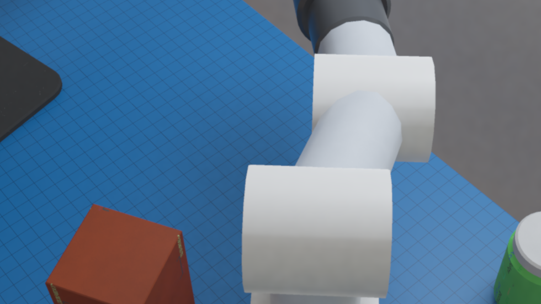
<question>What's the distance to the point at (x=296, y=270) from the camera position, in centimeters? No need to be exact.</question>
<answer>Estimated at 53 centimeters.</answer>
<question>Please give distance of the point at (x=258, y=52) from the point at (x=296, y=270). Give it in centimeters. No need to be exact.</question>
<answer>It comes to 52 centimeters.</answer>
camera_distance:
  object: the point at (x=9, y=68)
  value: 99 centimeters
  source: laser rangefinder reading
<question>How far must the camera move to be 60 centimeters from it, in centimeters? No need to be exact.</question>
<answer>That comes to 39 centimeters.</answer>
